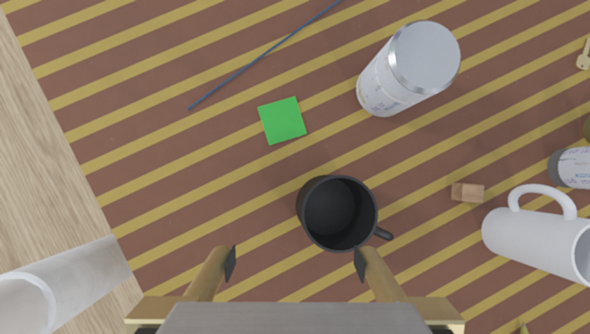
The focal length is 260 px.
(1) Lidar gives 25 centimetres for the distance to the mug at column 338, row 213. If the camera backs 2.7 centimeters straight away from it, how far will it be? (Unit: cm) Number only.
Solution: 27.7
